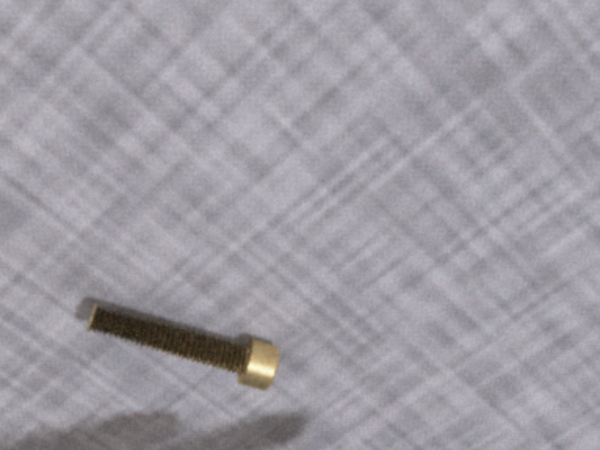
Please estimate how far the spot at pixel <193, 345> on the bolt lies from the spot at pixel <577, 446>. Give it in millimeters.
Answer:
92mm
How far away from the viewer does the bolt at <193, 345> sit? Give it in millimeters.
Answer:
142mm
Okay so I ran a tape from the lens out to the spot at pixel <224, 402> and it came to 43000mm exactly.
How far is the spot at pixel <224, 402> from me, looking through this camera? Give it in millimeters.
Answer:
43000mm can't be right. It looks like about 159mm.
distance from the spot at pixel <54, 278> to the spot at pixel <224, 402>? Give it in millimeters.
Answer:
46mm
